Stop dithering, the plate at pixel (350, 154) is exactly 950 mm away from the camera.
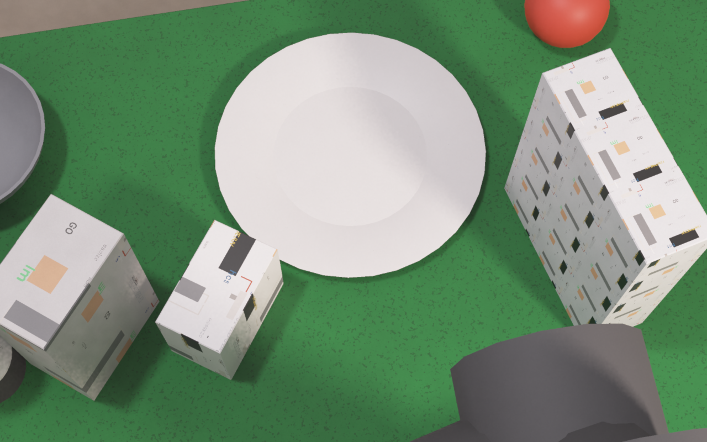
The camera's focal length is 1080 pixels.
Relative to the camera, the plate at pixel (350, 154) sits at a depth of 950 mm.
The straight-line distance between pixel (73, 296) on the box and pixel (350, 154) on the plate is 303 mm.
